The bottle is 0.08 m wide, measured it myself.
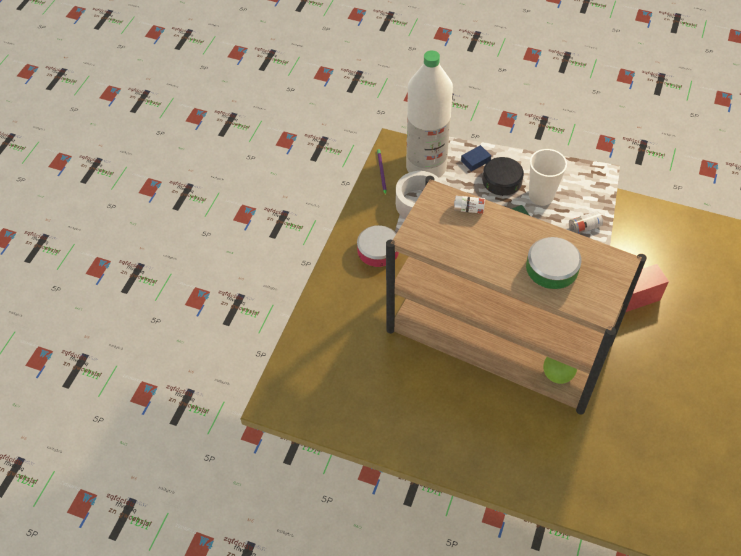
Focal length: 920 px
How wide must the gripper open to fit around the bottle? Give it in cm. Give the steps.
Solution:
Real size = 8.0 cm (from the question)
No estimate is needed, so the answer is 8.0 cm.
